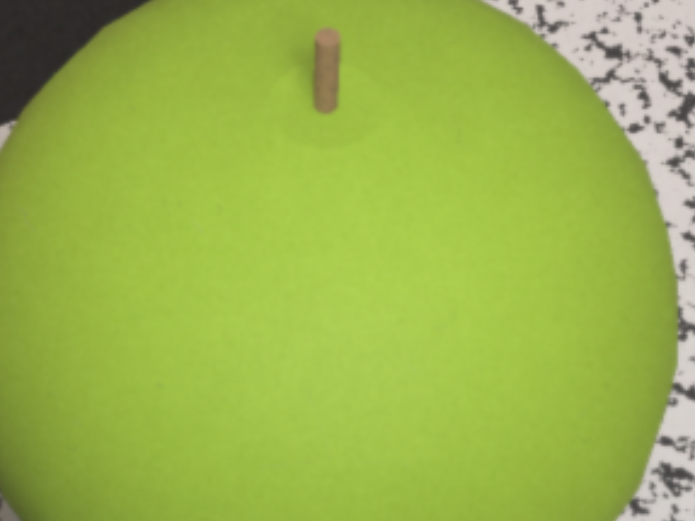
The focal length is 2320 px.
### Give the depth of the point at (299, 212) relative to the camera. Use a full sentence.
The point at (299, 212) is at a depth of 22.9 centimeters.

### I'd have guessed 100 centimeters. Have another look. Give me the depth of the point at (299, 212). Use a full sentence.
The distance from the camera to the point at (299, 212) is 22.9 centimeters.

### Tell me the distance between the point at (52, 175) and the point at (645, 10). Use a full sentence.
The vector from the point at (52, 175) to the point at (645, 10) has a length of 13.2 centimeters.

